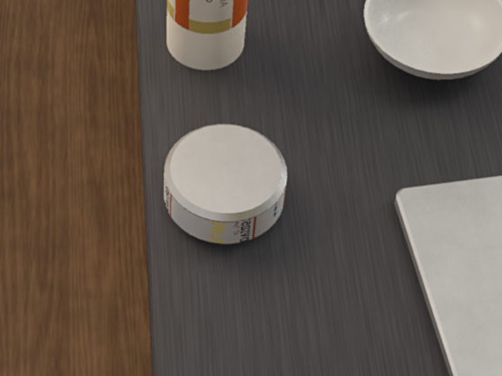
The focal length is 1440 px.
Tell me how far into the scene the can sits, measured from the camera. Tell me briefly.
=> The can sits about 98.4 centimeters away.
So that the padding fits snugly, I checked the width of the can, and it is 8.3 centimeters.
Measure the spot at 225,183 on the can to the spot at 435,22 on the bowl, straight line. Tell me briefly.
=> Straight line: 25.2 centimeters.
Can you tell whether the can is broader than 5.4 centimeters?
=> yes
